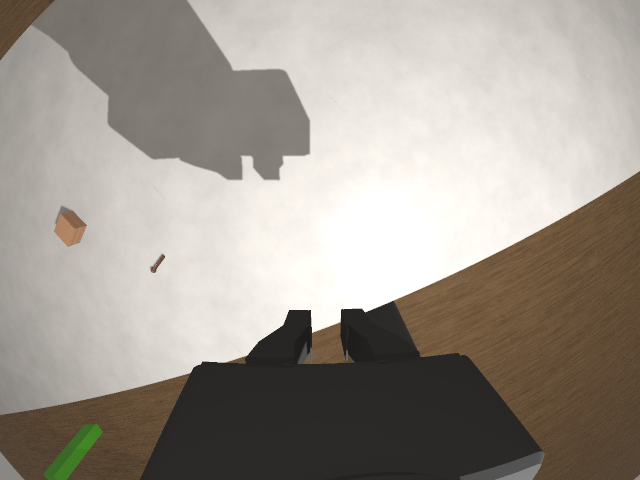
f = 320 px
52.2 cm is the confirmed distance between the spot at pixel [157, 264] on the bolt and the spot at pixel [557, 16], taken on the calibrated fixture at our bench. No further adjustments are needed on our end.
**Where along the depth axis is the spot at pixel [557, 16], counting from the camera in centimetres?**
about 22.8 cm

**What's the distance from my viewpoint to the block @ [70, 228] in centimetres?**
about 27.2 cm

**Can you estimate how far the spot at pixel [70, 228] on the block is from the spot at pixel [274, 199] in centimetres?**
about 23 cm

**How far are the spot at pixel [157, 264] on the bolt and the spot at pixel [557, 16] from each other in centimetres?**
52.2 cm

